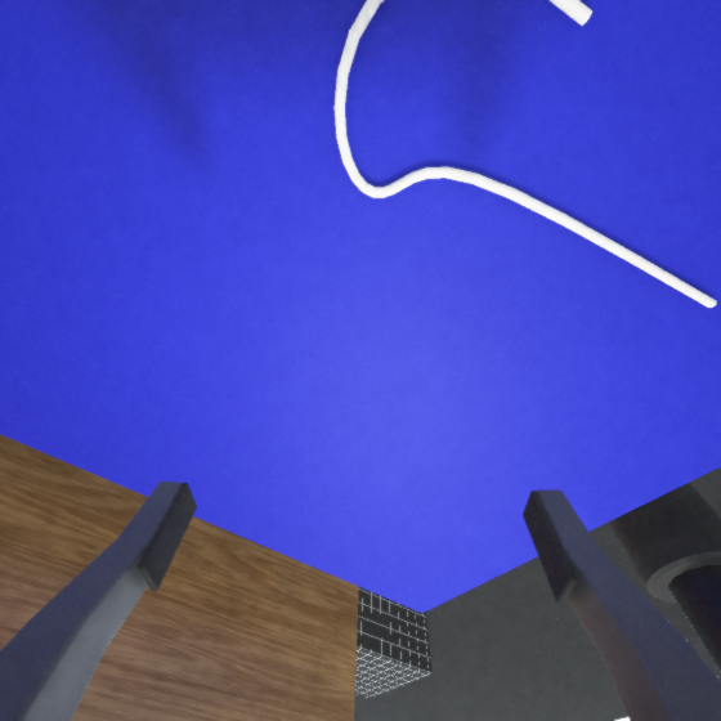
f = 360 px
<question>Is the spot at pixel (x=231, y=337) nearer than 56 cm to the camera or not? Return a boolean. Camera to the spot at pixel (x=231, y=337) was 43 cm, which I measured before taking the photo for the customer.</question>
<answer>True.</answer>
